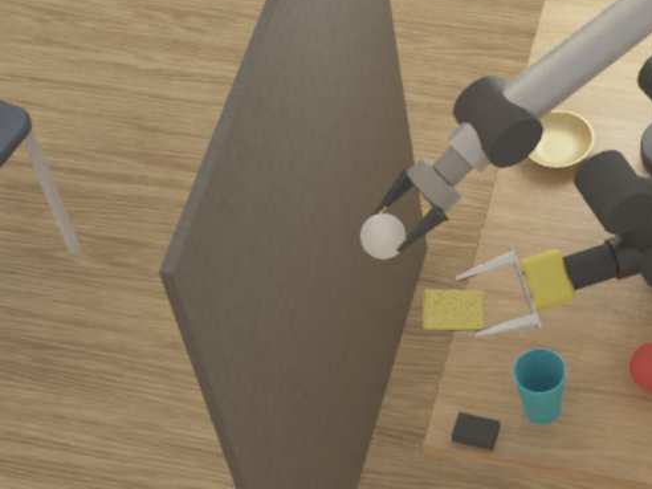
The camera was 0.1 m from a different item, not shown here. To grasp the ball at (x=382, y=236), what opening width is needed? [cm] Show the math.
Depth ≈ 271.5 cm
Opposite edges: (363, 226), (399, 243)
Apparent size = sqrt((399 - 363)^2 + (243 - 226)^2) = 40 px
Focal length ≈ 1850 px
Actual size = depth * apparent size / focal length = 271.5 * 40 / 1850 = 5.9 cm
